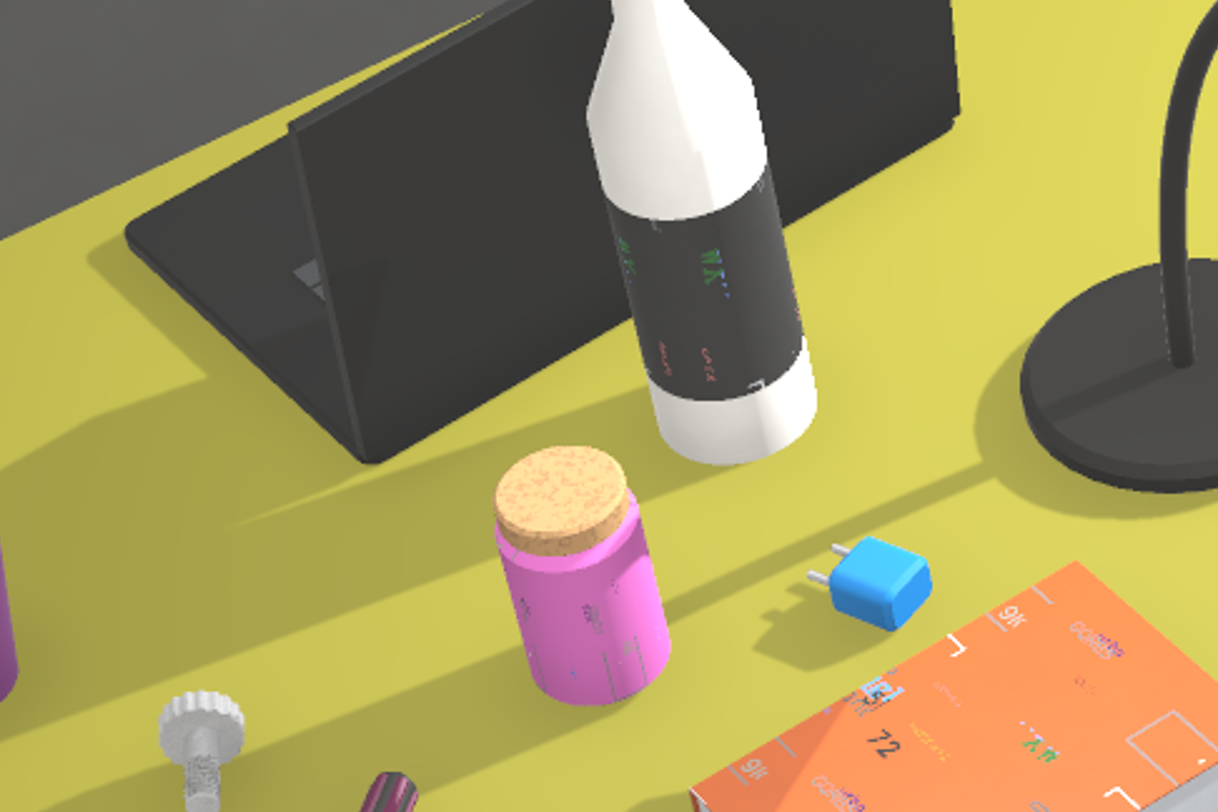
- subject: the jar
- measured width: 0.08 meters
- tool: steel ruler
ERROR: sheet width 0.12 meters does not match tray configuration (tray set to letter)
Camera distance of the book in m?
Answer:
2.86
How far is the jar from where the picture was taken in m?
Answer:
2.94
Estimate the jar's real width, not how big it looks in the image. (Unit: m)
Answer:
0.08
